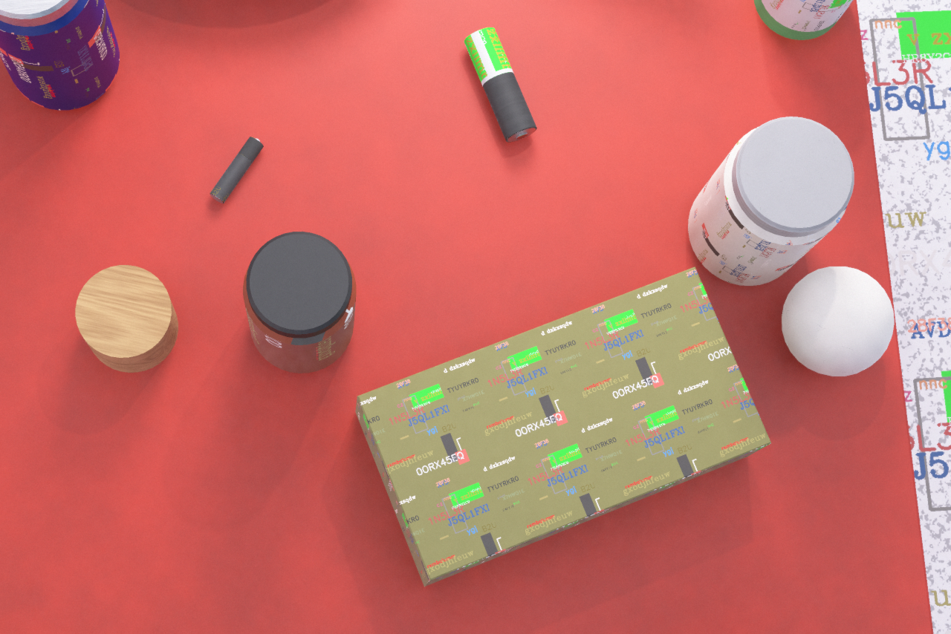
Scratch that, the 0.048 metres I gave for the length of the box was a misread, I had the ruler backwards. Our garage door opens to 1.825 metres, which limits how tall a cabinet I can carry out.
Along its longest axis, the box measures 0.216 metres.
